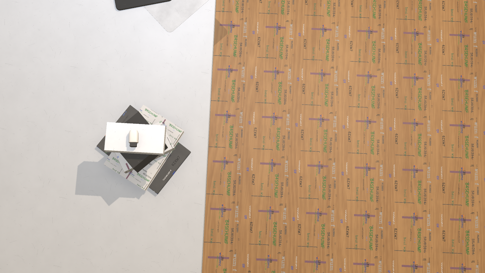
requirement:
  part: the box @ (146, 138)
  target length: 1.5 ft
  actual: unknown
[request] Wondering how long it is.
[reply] Approximately 0.5 ft
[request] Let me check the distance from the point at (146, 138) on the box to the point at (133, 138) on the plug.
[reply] Approximately 0.1 ft
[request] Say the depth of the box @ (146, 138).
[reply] Approximately 6 ft
